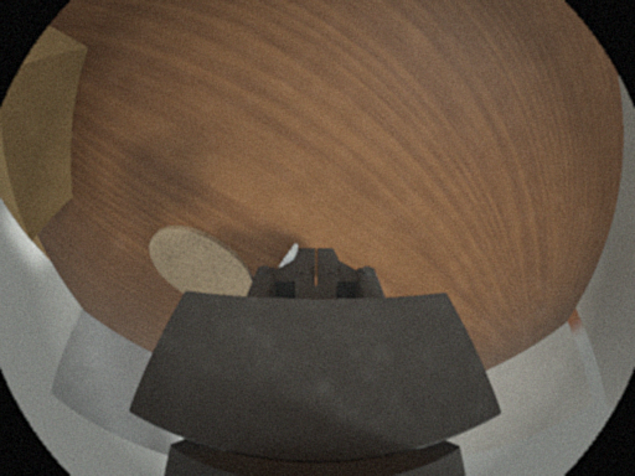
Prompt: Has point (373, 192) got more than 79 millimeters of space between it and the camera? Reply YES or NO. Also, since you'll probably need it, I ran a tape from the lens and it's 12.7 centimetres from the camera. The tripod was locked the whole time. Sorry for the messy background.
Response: YES

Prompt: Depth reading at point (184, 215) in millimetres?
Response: 142 millimeters

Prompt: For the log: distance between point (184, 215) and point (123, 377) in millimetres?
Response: 928 millimeters

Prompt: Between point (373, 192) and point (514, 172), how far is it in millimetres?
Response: 115 millimeters

